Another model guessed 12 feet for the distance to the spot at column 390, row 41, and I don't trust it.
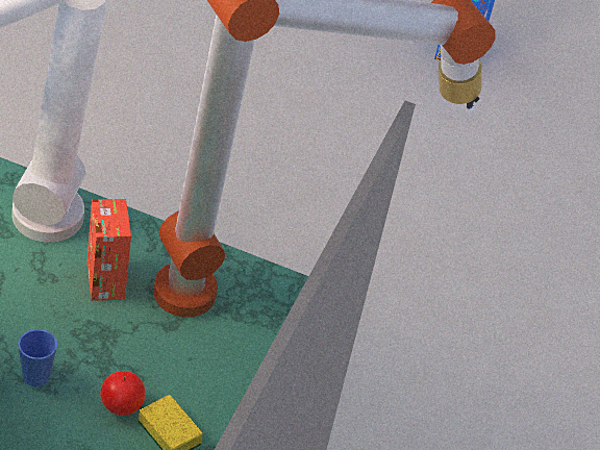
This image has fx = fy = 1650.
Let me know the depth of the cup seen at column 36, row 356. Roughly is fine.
~10 feet
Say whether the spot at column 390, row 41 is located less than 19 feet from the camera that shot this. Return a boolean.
True
